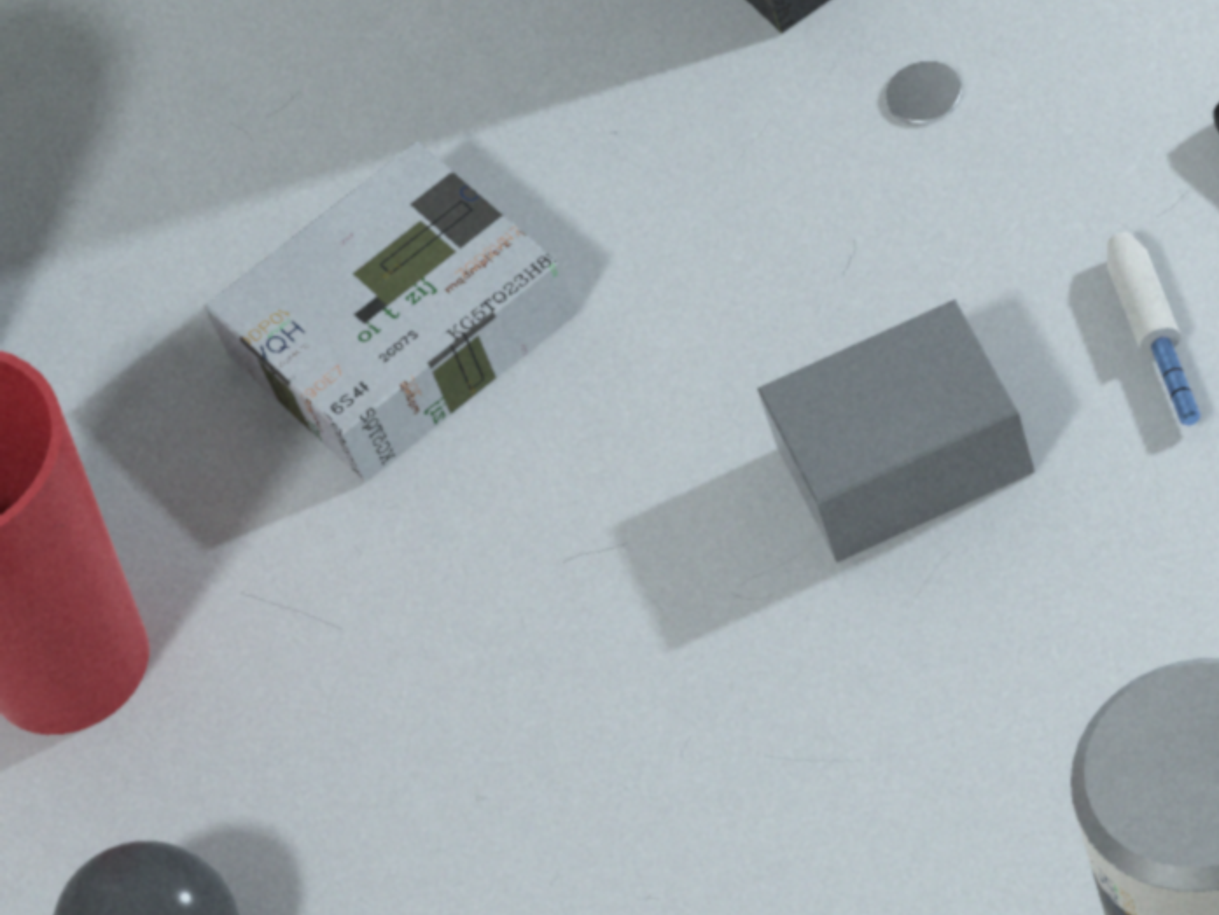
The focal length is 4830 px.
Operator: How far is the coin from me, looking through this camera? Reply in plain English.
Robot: About 1.47m from the camera.
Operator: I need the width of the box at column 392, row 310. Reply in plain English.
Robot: About 0.09m across.
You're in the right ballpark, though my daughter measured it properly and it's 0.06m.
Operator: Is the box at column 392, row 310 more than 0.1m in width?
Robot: no
